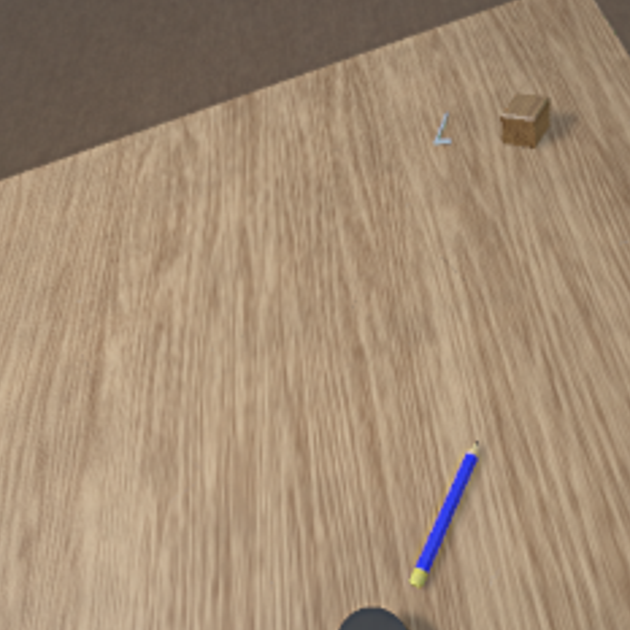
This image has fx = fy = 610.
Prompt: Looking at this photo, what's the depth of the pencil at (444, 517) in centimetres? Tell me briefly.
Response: Somewhere near 35 cm.

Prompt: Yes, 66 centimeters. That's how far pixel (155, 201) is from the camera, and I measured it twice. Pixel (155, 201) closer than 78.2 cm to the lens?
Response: yep

